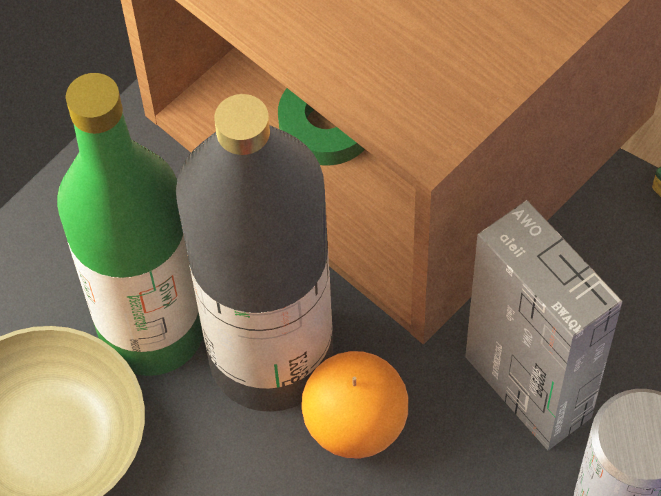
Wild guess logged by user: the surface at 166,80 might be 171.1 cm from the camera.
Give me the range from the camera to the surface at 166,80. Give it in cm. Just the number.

133.4

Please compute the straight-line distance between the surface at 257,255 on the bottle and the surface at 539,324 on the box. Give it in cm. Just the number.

18.5

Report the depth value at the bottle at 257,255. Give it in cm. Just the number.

105

